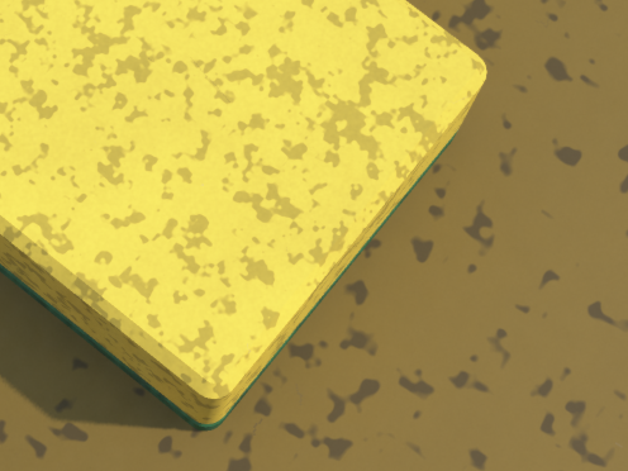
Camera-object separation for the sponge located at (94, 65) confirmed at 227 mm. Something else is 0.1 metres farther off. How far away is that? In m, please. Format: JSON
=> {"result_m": 0.327}
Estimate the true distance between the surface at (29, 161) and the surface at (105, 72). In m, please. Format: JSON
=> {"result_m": 0.014}
